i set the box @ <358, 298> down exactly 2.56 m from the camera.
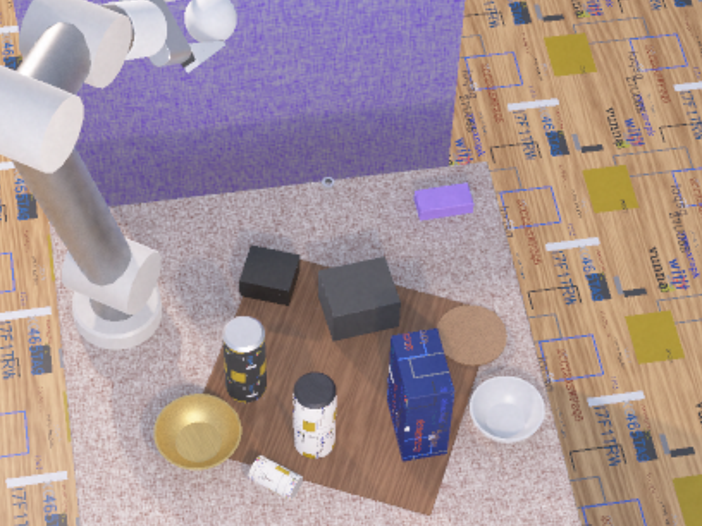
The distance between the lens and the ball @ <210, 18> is 2.48 m.
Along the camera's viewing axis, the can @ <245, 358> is 2.44 m out.
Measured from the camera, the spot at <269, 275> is 2.61 m away.
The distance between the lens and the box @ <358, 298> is 2.56 m.
